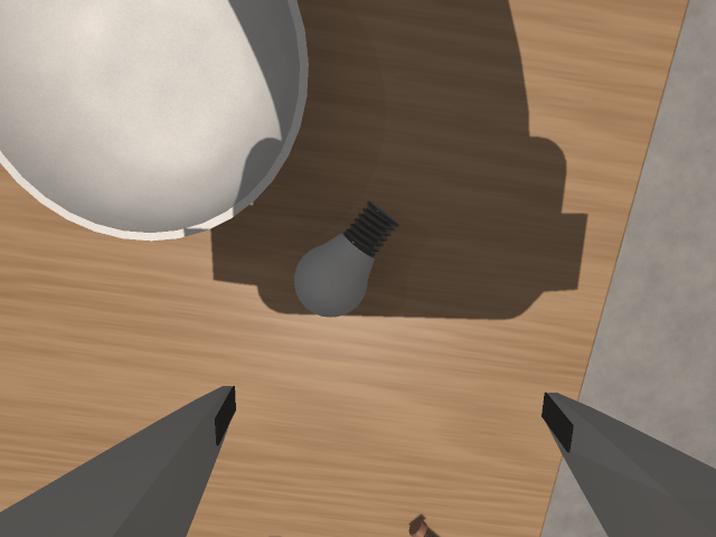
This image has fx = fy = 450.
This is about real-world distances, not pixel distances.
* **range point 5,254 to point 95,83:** 9 centimetres
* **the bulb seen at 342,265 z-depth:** 18 centimetres
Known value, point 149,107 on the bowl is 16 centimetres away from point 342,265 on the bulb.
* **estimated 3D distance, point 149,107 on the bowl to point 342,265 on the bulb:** 16 centimetres
